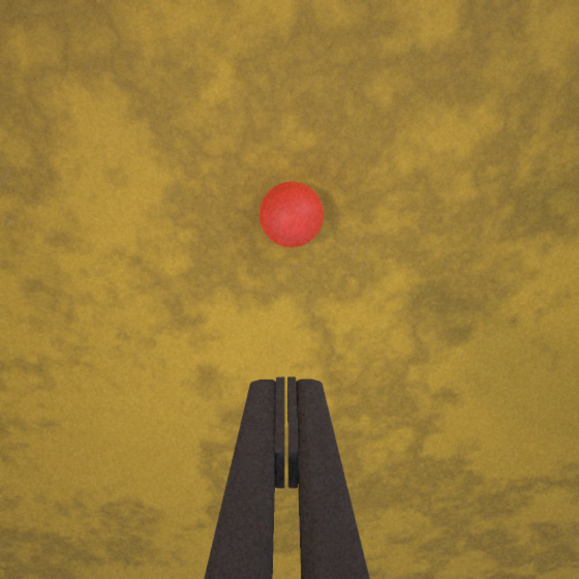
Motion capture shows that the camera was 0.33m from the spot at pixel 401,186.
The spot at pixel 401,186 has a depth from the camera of 0.33m.
